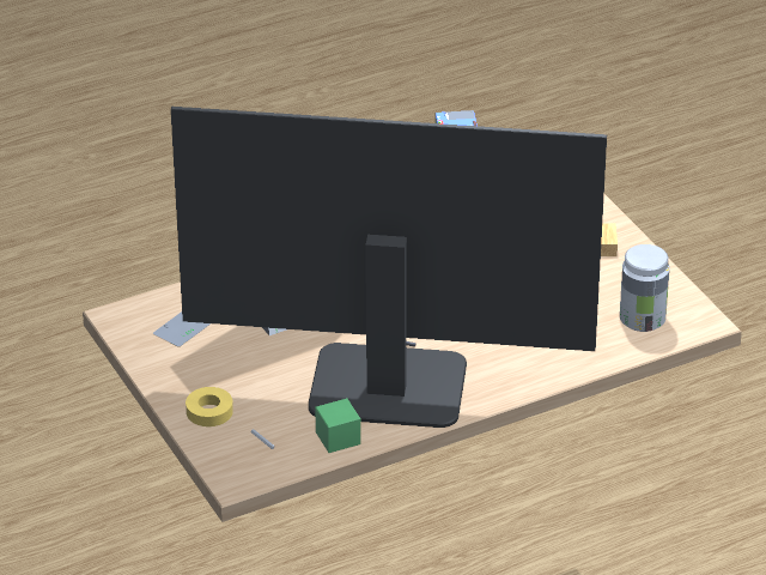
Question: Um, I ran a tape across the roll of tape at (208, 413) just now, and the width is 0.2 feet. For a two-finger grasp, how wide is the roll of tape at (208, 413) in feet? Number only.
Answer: 0.2

